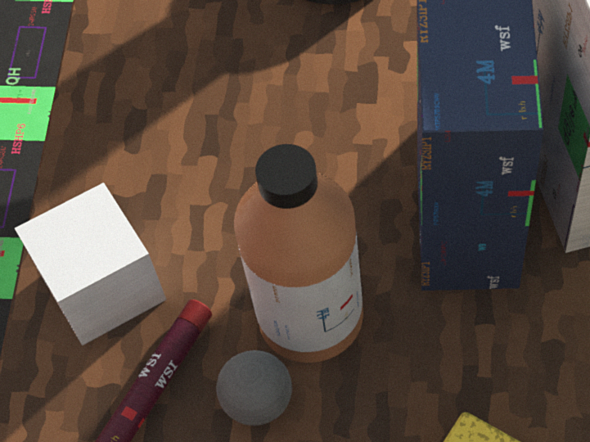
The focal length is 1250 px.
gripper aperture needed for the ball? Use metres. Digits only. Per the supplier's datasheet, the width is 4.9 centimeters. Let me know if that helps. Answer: 0.049
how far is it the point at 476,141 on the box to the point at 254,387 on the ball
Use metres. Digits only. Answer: 0.222
